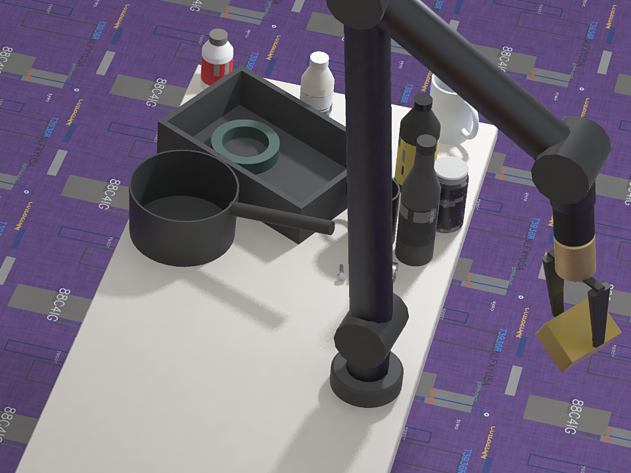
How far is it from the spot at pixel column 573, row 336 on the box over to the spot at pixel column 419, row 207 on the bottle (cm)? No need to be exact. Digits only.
47
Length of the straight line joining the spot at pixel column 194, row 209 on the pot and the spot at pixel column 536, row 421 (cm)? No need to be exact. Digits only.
91
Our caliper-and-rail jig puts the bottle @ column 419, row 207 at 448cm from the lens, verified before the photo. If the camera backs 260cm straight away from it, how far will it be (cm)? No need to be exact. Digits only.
708
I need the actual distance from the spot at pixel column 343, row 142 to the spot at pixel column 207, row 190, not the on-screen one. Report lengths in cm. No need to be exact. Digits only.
23
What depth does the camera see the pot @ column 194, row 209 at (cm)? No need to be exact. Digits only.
462
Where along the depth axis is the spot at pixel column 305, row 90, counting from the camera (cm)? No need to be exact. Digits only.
470
